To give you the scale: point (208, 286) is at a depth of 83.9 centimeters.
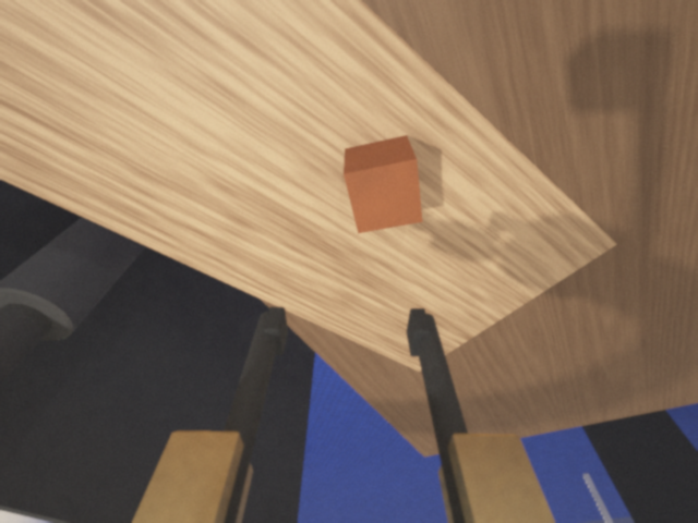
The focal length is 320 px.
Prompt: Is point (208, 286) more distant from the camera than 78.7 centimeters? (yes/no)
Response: Yes

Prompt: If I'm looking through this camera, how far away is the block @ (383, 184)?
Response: 25.5 centimeters

